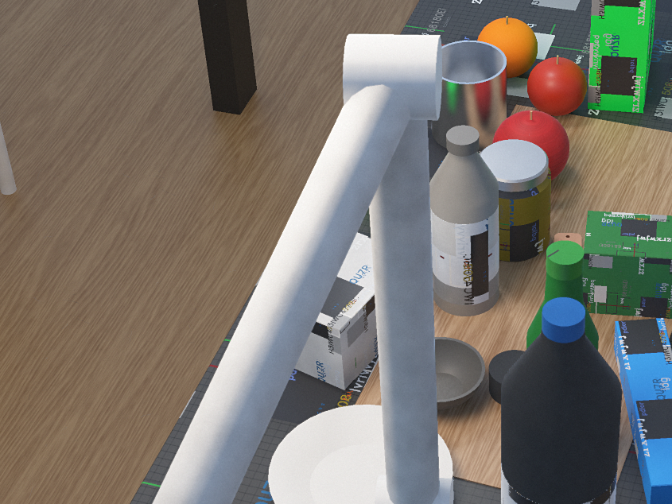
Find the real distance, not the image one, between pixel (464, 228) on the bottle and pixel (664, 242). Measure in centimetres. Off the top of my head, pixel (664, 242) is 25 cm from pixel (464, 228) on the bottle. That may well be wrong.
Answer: 19 cm.
